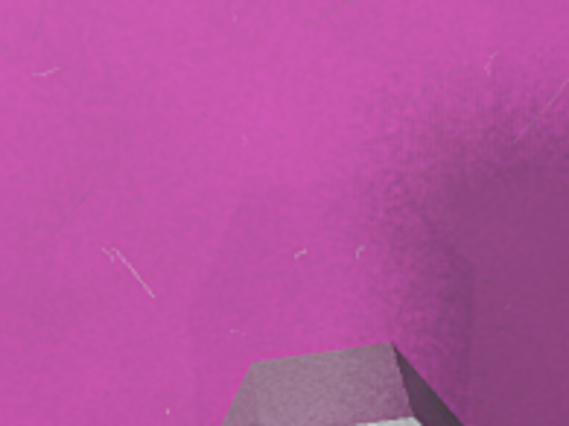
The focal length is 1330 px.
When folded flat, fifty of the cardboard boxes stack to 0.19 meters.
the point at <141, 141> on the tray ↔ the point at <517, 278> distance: 0.042 meters.
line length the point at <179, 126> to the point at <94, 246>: 0.016 meters.
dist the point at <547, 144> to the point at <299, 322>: 0.031 meters.
